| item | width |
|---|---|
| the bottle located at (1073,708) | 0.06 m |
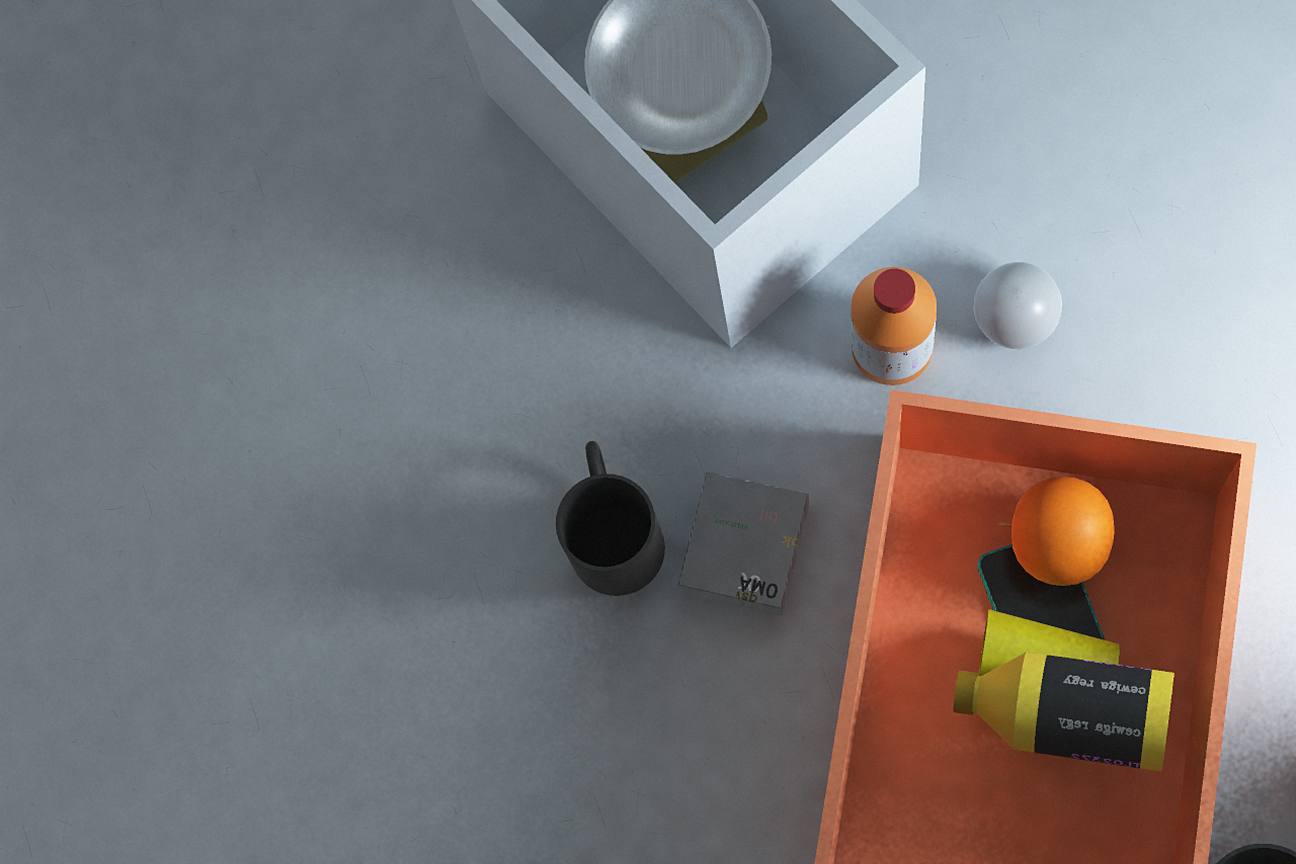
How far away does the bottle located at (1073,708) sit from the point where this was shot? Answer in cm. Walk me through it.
Real size ~ 6.0 cm, as given
Endpoints: (1055, 755), (1068, 658)
Size in the image = sqrt((1068 - 1055)**2 + (755 - 658)**2) = 98 px
Focal length ~ 2310 px
Depth = focal length * real size / size in the image = 2310 * 6.0 / 98 = 141.4 cm
